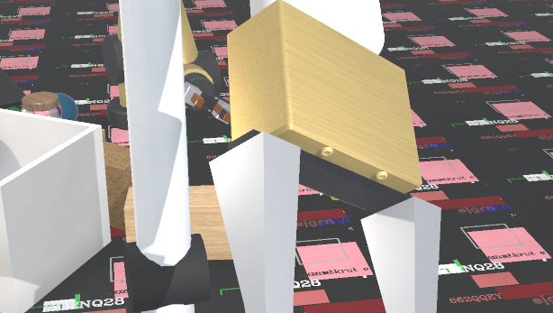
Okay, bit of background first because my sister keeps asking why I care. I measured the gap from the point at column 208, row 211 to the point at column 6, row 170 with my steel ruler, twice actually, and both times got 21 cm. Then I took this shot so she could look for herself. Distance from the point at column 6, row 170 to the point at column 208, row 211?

21 cm

